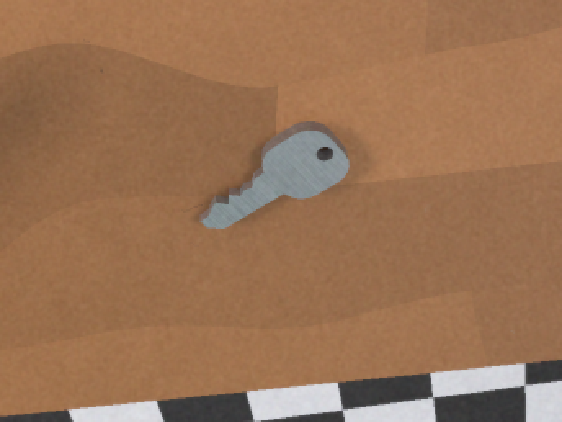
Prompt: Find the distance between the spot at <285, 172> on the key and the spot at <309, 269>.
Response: 1.4 inches.

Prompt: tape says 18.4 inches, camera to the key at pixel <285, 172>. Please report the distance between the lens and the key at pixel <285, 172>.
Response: 18.4 inches.

